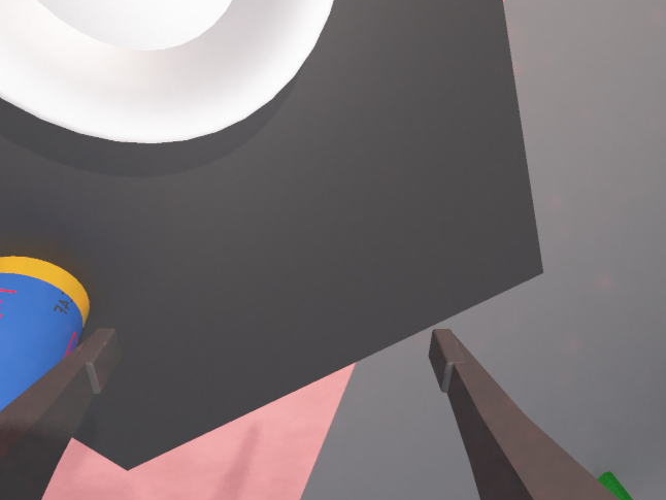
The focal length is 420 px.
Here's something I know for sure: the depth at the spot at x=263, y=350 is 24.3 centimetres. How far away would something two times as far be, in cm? 48.6 centimetres.
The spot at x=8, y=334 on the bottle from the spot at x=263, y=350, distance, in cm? 12.5 centimetres.
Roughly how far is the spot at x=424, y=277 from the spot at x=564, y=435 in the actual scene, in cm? 188.5 centimetres.
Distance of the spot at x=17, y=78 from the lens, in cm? 13.1 centimetres.
